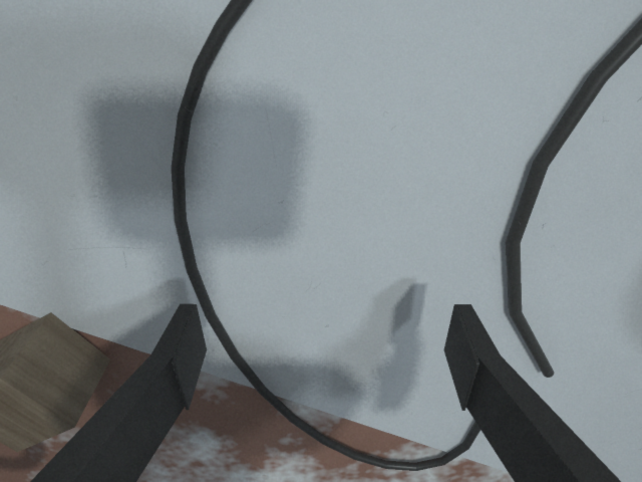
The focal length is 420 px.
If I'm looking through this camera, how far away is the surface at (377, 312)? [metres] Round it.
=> 0.16 m
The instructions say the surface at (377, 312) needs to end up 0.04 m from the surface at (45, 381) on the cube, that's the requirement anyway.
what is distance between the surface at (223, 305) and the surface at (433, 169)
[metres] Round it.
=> 0.09 m
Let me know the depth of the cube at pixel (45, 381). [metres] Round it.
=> 0.14 m
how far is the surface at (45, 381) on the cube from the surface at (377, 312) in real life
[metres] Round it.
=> 0.12 m
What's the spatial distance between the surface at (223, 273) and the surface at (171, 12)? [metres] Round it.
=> 0.08 m
